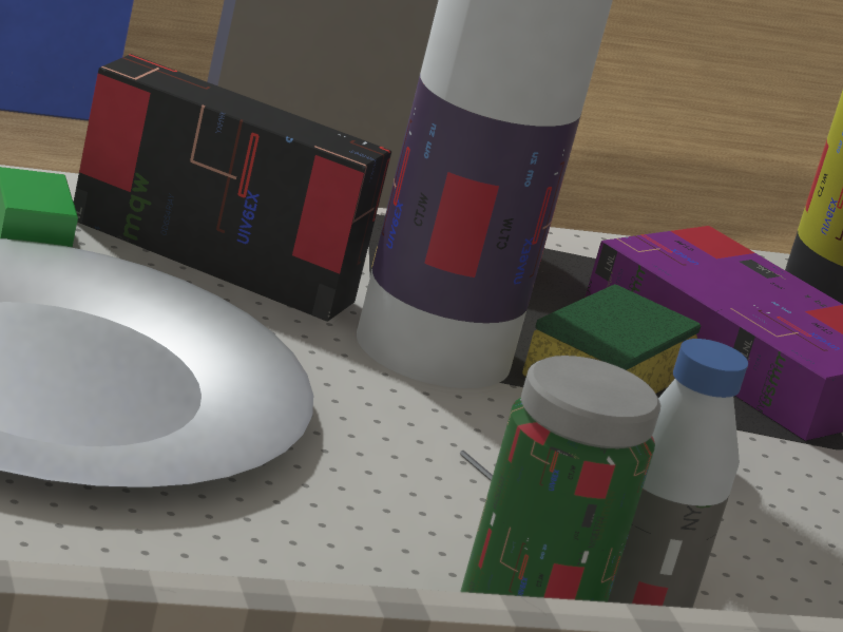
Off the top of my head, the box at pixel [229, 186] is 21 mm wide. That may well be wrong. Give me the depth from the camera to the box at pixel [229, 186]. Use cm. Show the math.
Physical span ≈ 10.1 cm
Edge pixels: (195, 268), (257, 102)
Span in the image = √((257 − 195)² + (268 − 102)²) = 177 px
Focal length ≈ 2580 px
Depth = focal length × physical span ÷ span in the image = 2580 × 10.1 ÷ 177 = 147.2 cm
